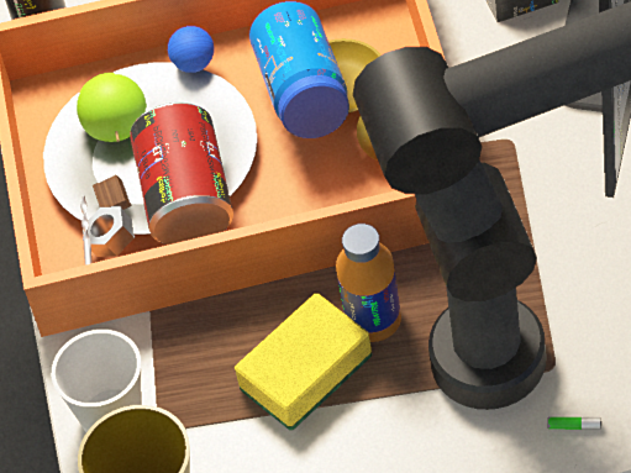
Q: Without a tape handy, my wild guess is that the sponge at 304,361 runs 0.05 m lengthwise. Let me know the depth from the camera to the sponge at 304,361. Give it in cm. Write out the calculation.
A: Physical span ≈ 10.4 cm
Edge pixels: (258, 403), (348, 319)
Span in the image = √((348 − 258)² + (403 − 319)²) = 123 px
Focal length ≈ 2500 px
Depth = focal length × physical span / span in the image = 2500 × 10.4 / 123 = 211.4 cm
